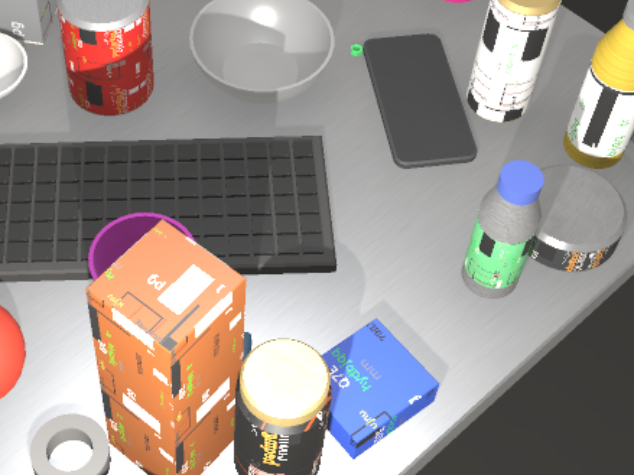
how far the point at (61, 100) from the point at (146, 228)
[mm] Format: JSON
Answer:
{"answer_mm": 238}
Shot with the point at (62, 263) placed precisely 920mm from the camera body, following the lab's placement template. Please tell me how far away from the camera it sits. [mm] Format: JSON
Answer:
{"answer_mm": 920}
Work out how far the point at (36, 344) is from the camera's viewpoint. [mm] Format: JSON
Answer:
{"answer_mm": 894}
